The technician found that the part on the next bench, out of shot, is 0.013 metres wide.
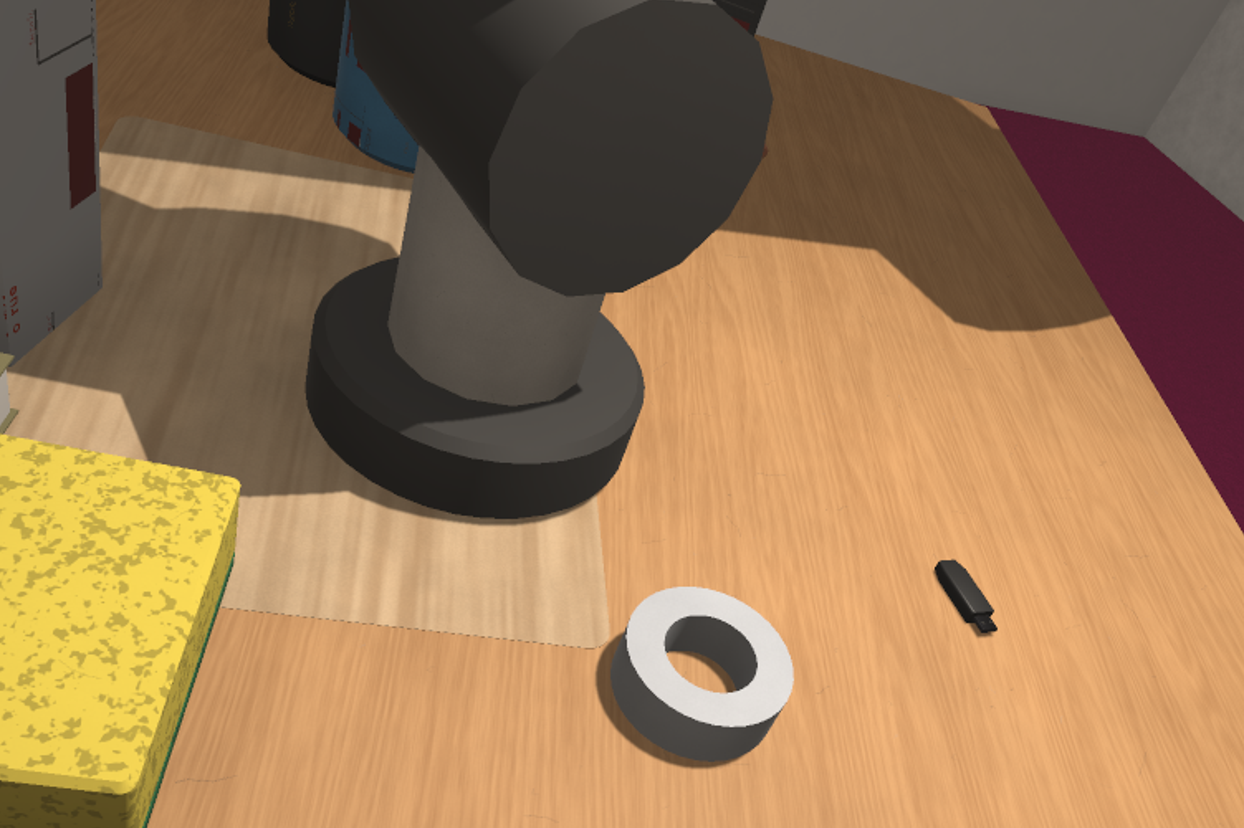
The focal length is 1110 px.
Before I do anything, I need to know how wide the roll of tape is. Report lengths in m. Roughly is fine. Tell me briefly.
Around 0.06 metres, I'd say.
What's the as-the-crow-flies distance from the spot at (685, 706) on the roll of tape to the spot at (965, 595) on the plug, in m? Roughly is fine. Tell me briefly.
About 0.15 metres.
